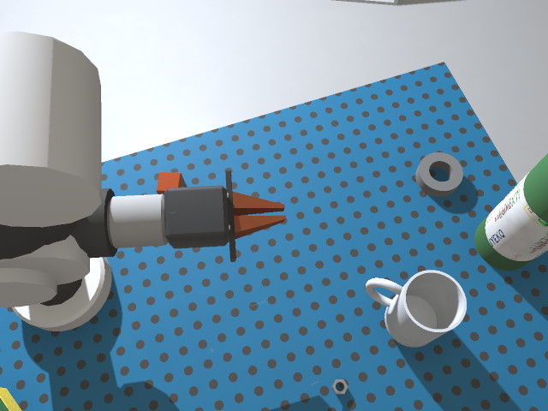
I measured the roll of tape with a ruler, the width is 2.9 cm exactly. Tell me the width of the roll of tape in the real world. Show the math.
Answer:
Physical size = 2.9 cm (given)
No estimate is needed, so the answer is 2.9 cm.
